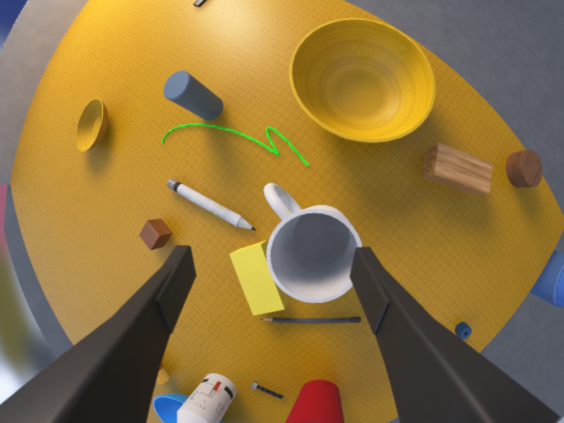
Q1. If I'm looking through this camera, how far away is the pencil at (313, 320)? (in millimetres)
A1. 263

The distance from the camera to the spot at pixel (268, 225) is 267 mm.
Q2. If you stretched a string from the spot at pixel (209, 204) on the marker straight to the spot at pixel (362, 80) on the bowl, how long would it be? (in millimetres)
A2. 233

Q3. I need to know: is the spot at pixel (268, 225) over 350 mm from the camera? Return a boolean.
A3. false

